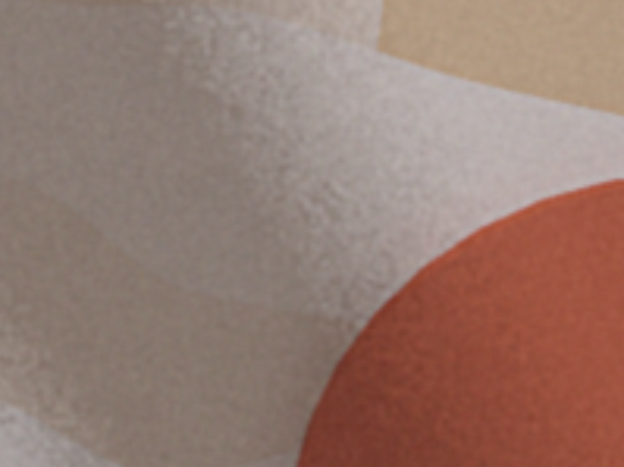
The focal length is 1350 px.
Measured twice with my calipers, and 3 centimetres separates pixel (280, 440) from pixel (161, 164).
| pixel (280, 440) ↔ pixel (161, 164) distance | 3 centimetres |
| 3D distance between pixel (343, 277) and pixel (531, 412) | 2 centimetres |
